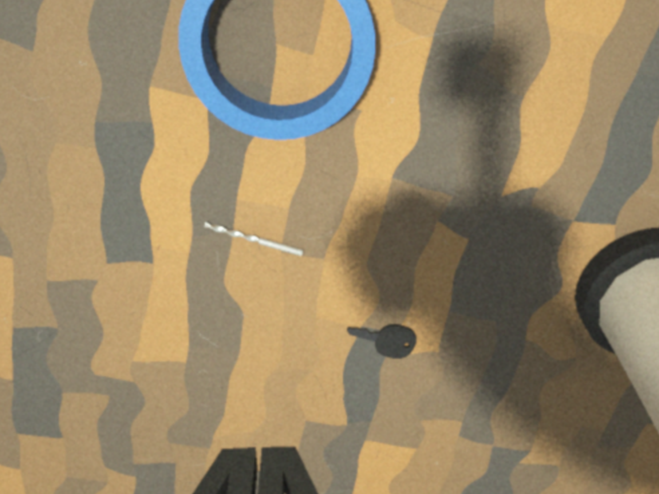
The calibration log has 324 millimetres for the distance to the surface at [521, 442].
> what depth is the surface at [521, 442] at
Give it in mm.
324 millimetres.
